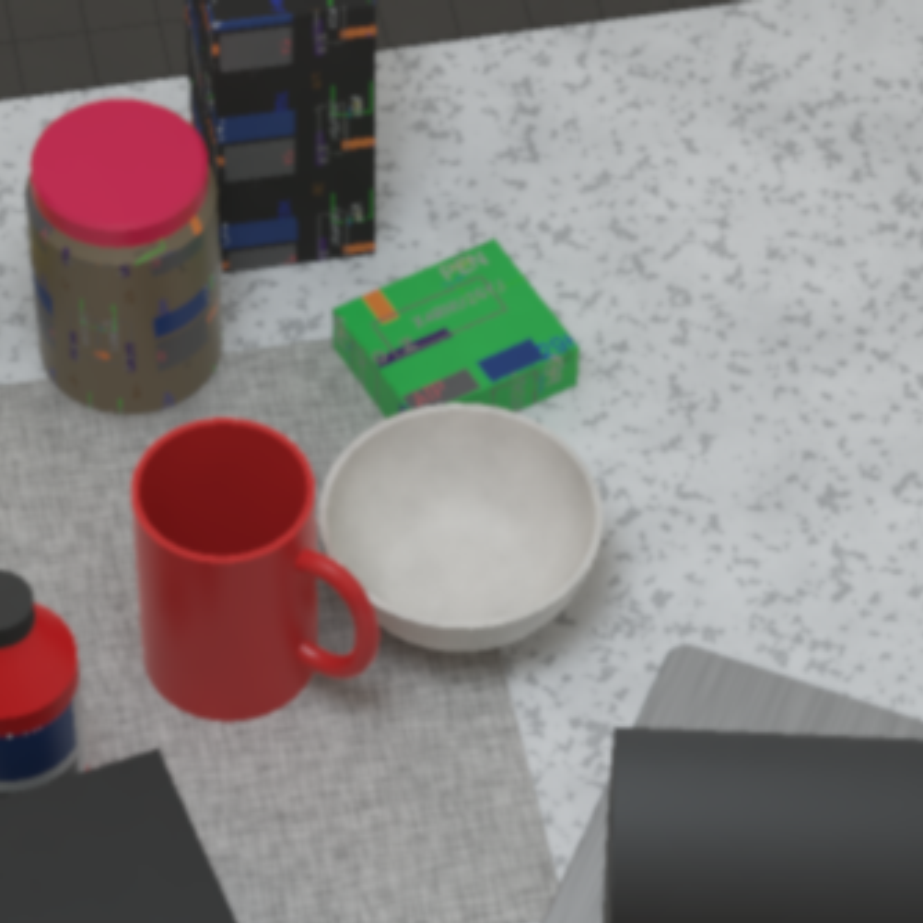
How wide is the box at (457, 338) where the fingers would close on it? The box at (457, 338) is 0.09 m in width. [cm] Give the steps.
True span ≈ 9.0 cm (as stated)
So the width is 9.0 cm.
